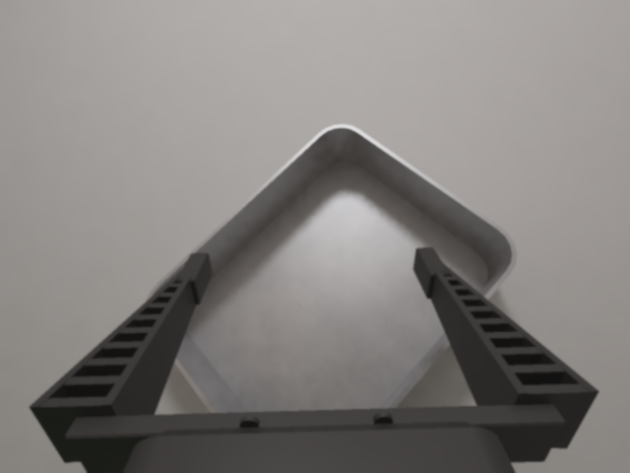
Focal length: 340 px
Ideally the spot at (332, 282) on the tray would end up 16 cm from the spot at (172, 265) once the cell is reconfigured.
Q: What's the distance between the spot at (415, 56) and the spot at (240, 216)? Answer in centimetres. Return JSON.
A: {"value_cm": 22.6}
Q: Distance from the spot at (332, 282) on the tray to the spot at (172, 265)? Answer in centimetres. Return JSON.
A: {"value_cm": 13.1}
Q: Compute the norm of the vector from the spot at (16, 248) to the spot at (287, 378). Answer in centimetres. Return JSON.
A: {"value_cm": 27.6}
